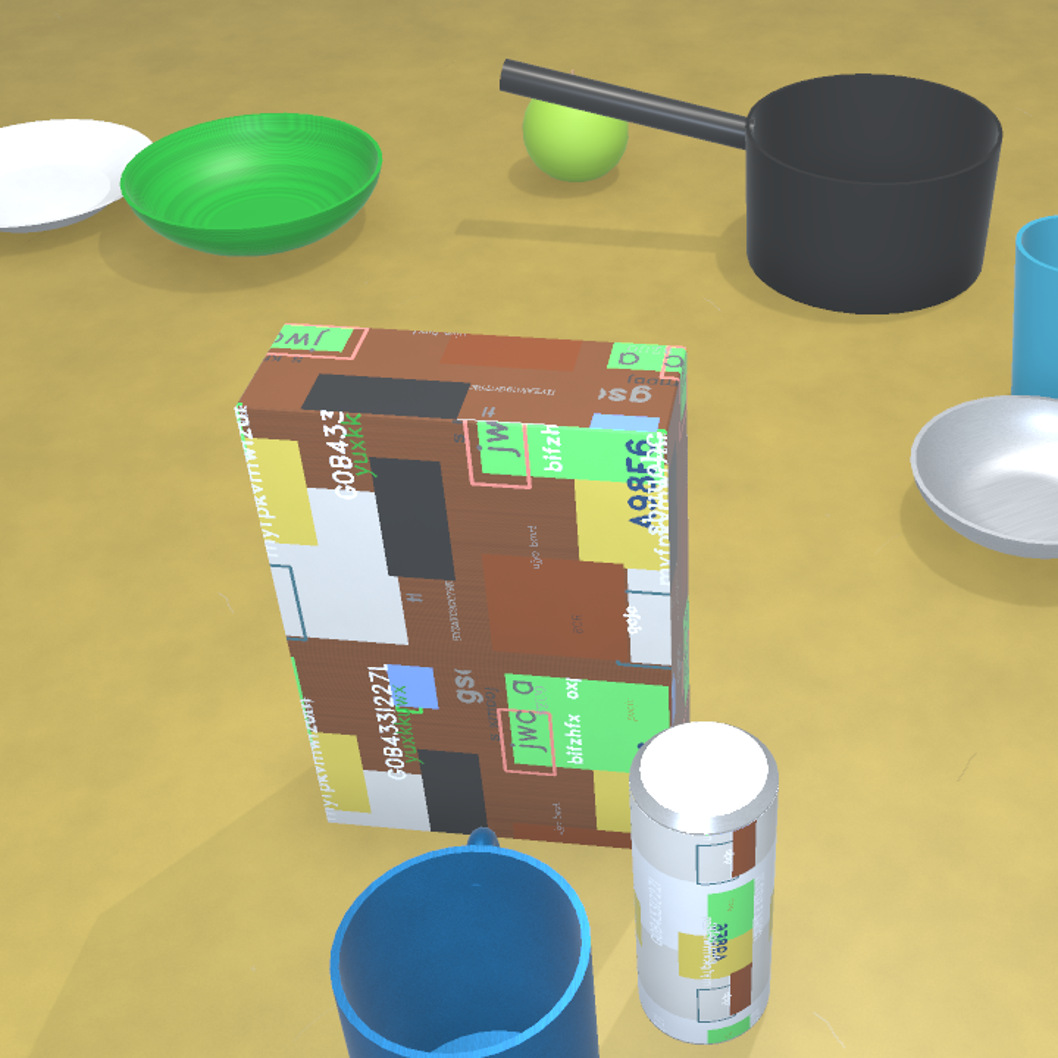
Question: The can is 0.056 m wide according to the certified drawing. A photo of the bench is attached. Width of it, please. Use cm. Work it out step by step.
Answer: Physical size ≈ 5.6 cm, as given
So the width is 5.6 cm.
